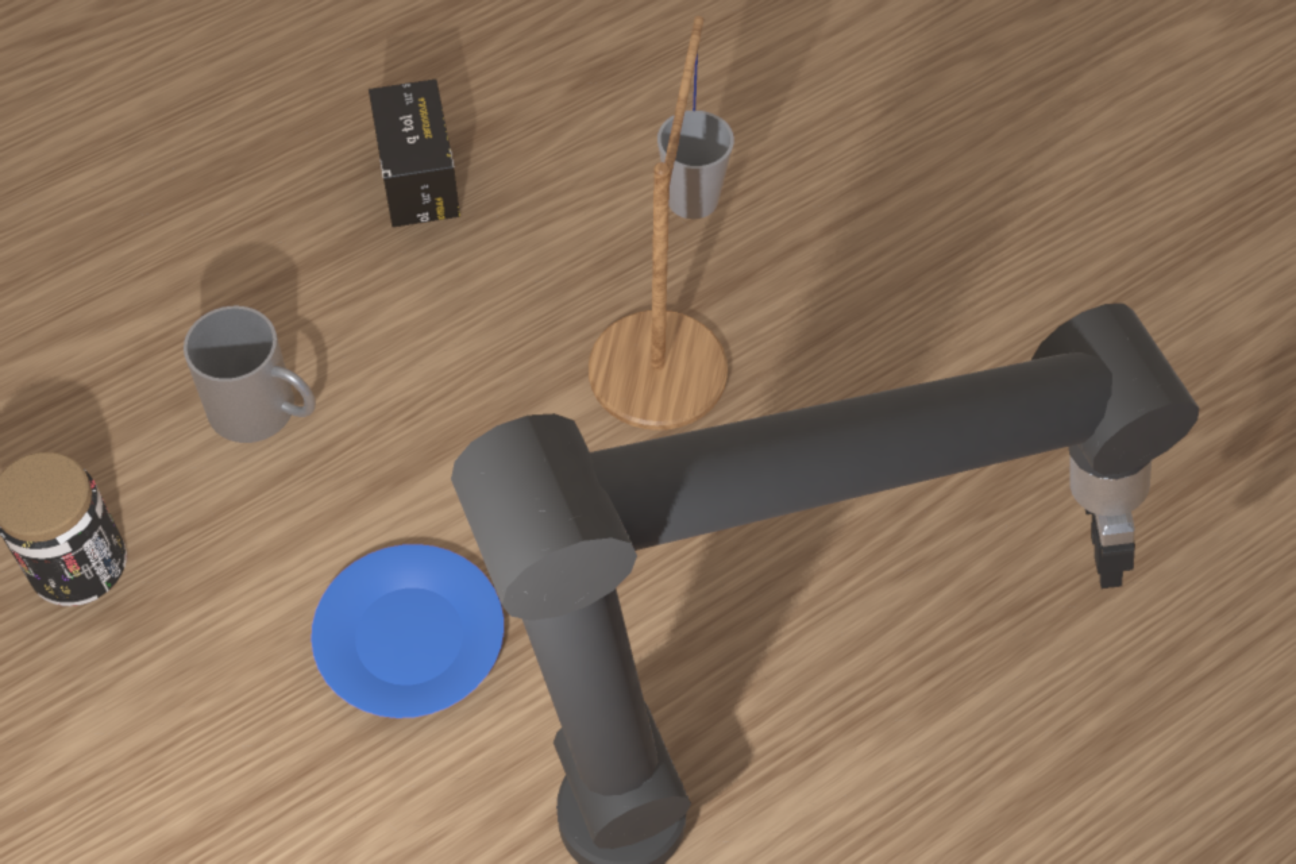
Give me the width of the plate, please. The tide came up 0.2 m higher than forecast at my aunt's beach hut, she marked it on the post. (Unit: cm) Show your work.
Distance from the camera: about 158.6 cm
Endpoints: (312, 631), (502, 631)
Size in pixels = 502 - 312 = 190 px
Focal length: about 1830 px
Actual size = distance from the camera * size in pixels / focal length = 158.6 * 190 / 1830 = 16.5 cm
